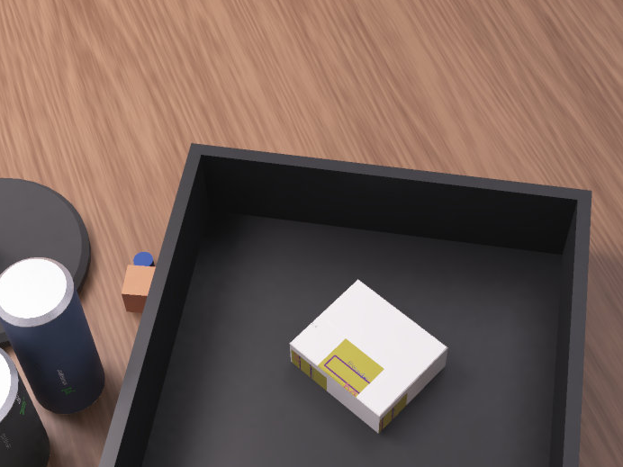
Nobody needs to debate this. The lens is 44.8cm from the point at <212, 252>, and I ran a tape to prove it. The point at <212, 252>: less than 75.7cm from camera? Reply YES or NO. YES
